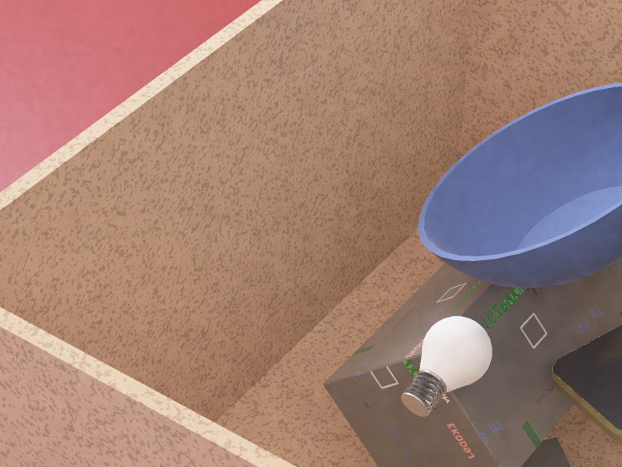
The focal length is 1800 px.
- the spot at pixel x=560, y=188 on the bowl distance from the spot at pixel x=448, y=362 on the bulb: 5.2 in
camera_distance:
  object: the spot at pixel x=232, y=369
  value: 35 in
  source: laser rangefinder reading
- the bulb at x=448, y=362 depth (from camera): 28.9 in
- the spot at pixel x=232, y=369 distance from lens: 35 in
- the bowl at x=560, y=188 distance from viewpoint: 32.6 in
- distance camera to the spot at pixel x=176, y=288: 31.9 in
